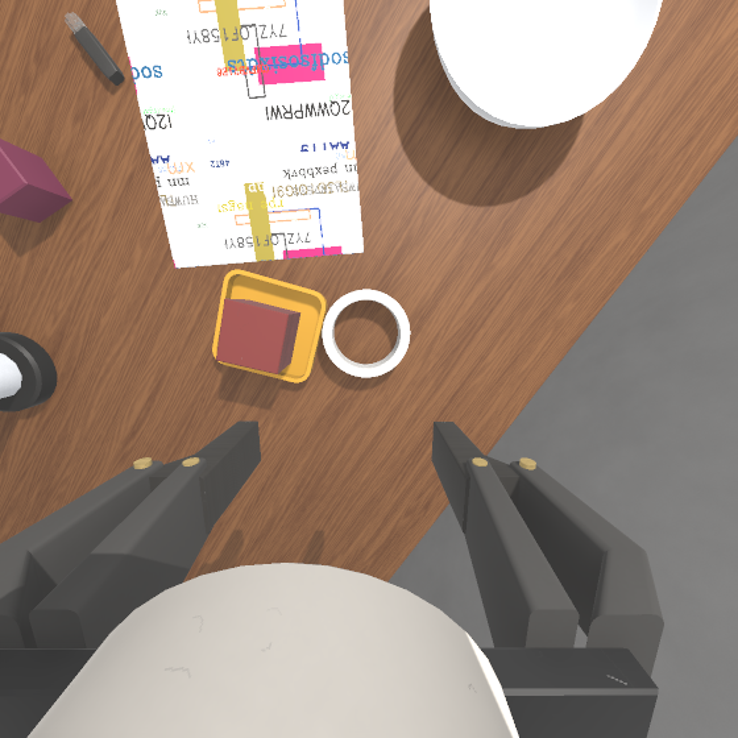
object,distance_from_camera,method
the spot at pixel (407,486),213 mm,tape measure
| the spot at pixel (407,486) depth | 213 mm |
